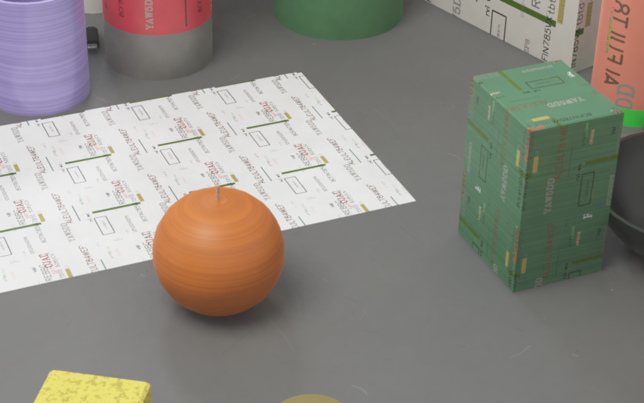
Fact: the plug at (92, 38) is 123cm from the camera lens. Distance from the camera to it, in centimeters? 123
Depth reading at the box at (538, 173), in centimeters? 91
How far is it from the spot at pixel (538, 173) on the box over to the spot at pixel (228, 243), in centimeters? 19
